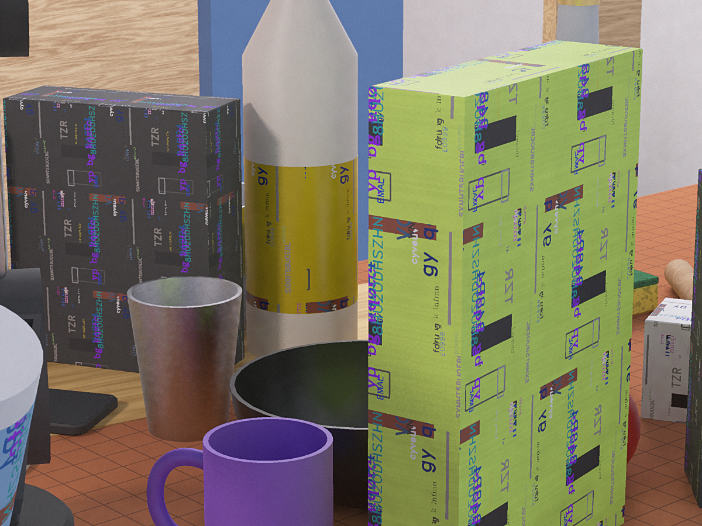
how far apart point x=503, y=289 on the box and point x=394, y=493 12.4 centimetres
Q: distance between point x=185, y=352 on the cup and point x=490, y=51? 430.3 centimetres
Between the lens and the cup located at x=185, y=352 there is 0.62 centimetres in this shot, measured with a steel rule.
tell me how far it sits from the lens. Roughly 126.5 centimetres. The 0.62 centimetres figure must have the wrong number or unit.
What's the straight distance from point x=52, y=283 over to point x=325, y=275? 20.8 centimetres
